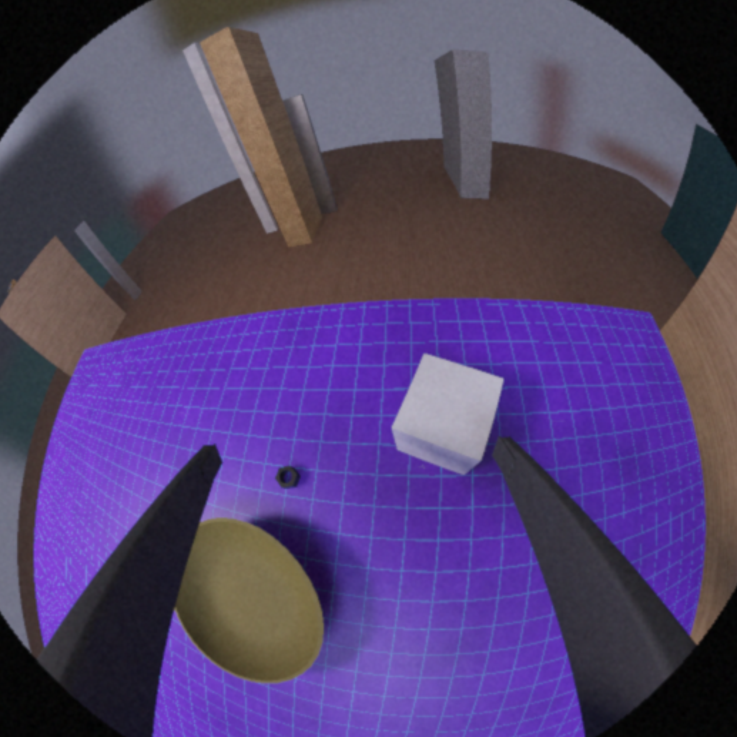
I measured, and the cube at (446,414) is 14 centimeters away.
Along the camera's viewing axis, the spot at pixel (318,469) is 19 centimeters out.
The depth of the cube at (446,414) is 14 centimeters.
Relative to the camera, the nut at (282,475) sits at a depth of 18 centimeters.
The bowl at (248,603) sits 13 centimeters from the camera.
